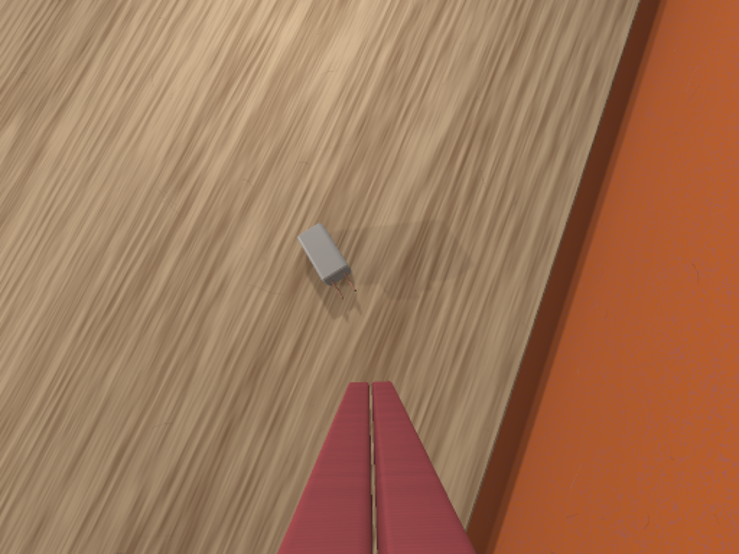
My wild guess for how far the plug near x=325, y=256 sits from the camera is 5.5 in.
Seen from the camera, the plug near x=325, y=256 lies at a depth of 11.8 in.
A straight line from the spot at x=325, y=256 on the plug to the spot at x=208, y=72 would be 10.4 in long.
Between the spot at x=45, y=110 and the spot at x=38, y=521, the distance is 16.7 in.
